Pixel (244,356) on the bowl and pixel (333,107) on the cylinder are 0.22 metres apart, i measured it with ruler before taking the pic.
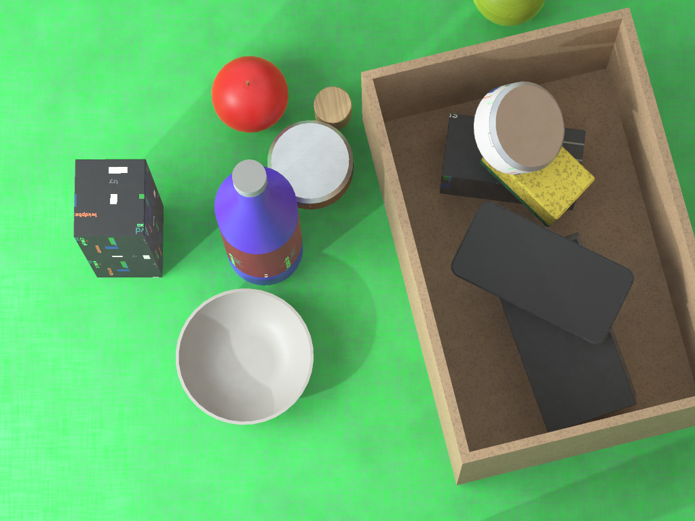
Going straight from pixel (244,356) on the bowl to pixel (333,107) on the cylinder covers 0.22 metres.
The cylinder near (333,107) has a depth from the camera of 2.03 metres.
